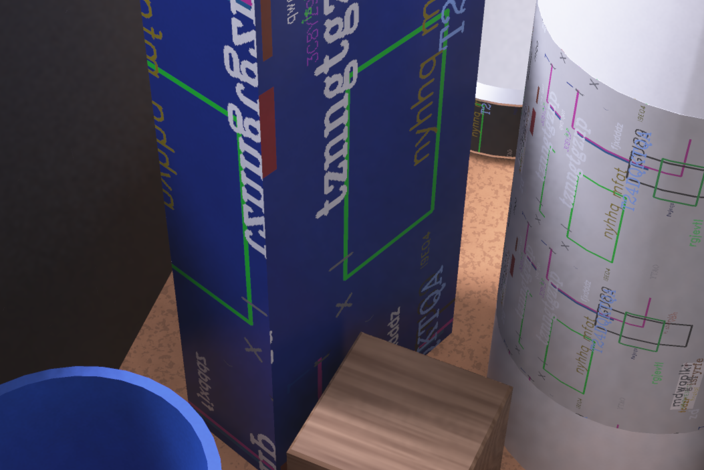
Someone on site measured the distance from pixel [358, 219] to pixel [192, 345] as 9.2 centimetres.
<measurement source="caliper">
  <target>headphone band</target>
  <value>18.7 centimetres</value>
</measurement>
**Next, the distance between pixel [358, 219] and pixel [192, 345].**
9.2 centimetres

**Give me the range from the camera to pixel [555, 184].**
around 43.7 centimetres

